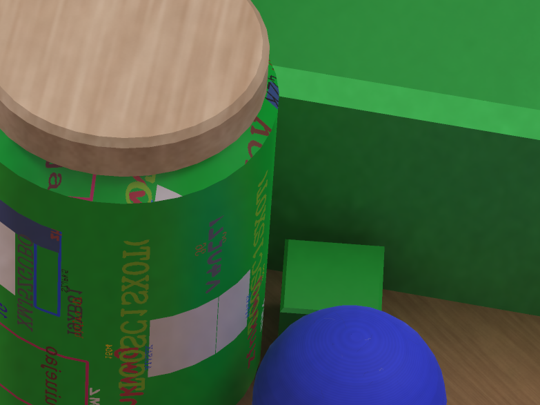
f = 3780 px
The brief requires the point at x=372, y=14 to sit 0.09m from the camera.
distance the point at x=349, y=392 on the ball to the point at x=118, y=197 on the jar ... 0.09m
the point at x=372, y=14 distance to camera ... 1.26m
